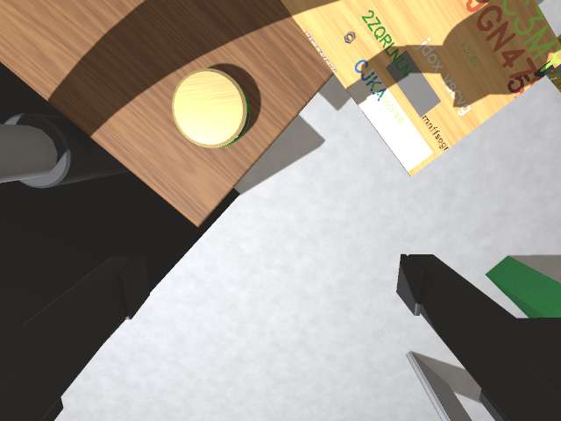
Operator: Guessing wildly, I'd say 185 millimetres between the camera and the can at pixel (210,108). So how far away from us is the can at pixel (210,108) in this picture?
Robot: around 320 millimetres
